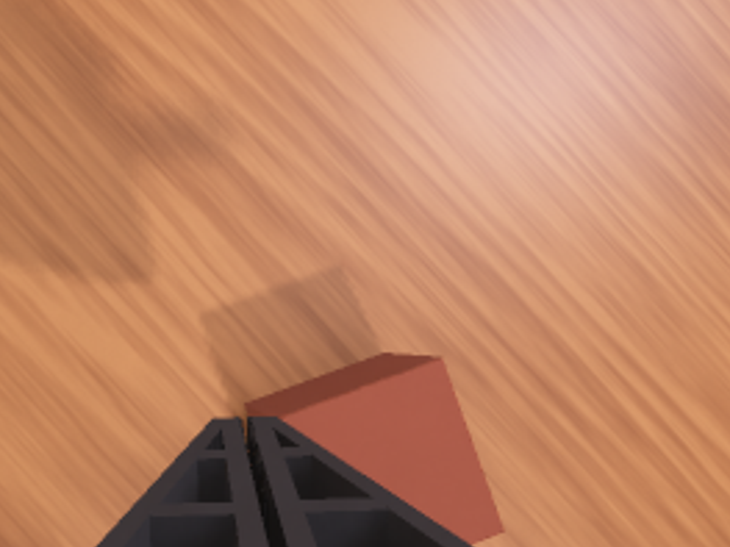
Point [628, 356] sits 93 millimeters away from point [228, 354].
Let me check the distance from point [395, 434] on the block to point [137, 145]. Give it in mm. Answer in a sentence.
The straight-line distance between point [395, 434] on the block and point [137, 145] is 82 millimeters.
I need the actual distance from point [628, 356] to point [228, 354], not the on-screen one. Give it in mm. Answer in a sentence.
Measured point to point, point [628, 356] and point [228, 354] are 93 millimeters apart.
